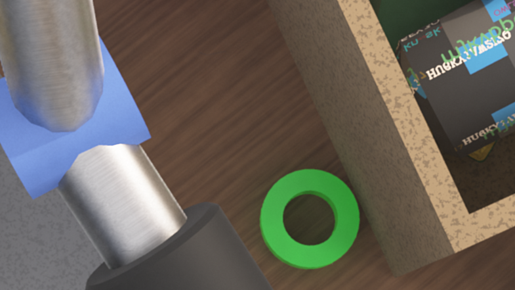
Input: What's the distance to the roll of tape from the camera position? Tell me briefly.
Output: Maybe 36 in.
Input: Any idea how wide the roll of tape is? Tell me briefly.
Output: Close to 2.3 in.
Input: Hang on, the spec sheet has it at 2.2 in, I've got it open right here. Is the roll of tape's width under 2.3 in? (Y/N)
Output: Y
